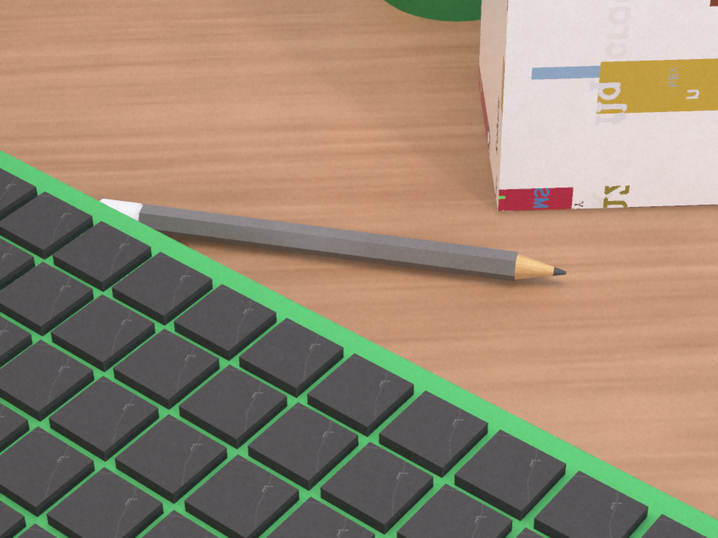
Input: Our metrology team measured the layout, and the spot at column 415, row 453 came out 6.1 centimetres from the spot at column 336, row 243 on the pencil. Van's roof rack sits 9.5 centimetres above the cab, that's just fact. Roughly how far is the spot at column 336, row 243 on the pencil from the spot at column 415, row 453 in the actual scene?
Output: 6.1 centimetres.
